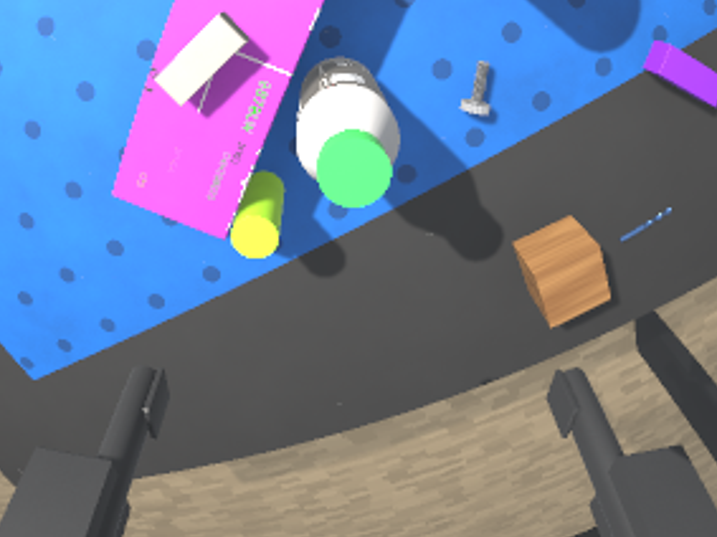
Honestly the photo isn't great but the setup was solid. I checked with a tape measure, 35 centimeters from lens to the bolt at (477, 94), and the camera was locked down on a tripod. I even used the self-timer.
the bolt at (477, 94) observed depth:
35 centimeters.
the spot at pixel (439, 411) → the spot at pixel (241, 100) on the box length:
167 centimeters.
